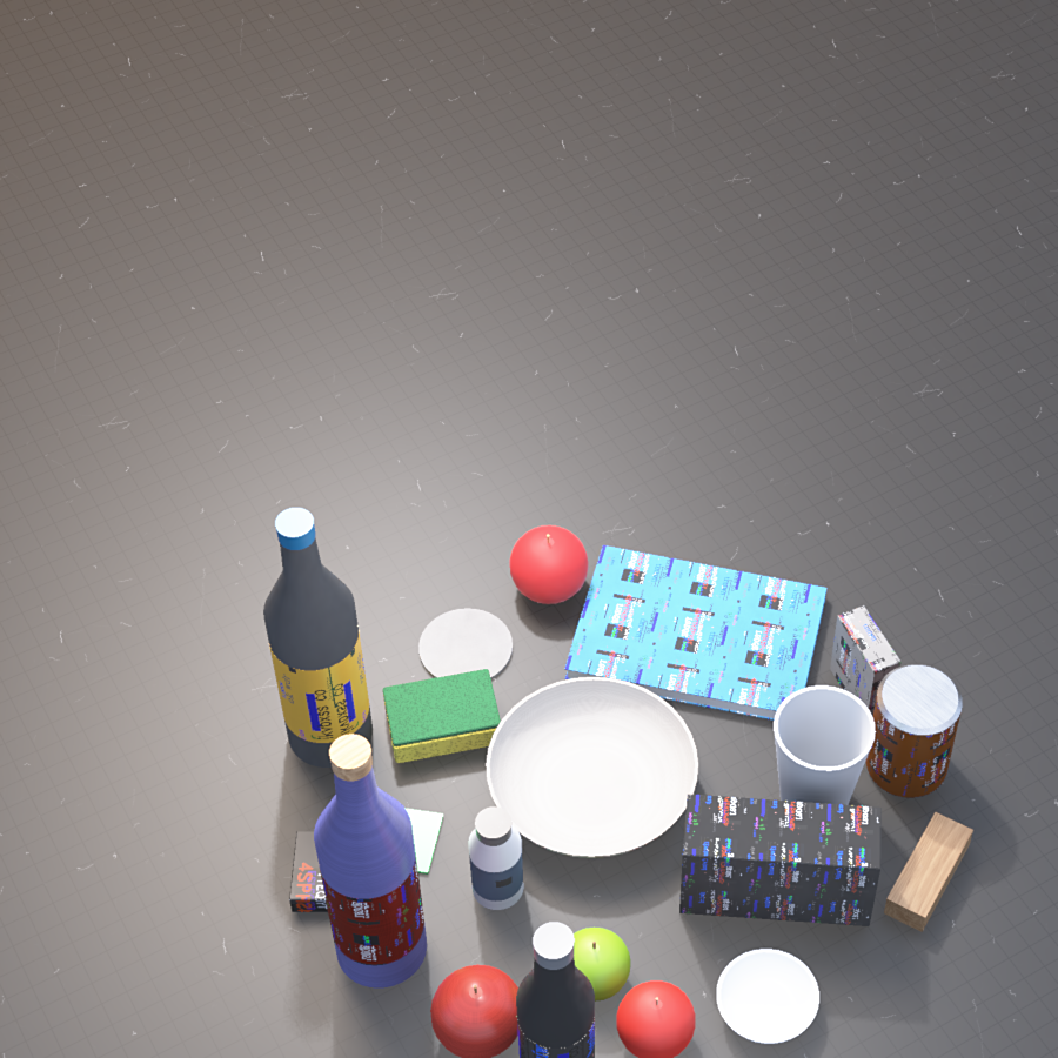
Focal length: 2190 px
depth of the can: 187 cm
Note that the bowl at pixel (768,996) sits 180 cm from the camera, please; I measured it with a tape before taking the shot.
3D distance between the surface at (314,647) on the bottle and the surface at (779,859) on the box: 42 cm
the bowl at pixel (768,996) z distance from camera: 180 cm
